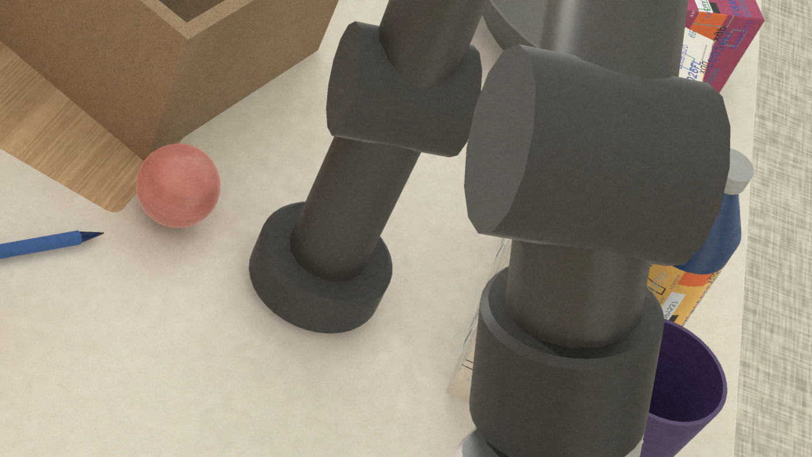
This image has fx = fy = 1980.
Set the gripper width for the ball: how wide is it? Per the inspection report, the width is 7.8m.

7.8m can't be right. It looks like about 0.06m.

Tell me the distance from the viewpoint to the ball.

Approx. 1.3m

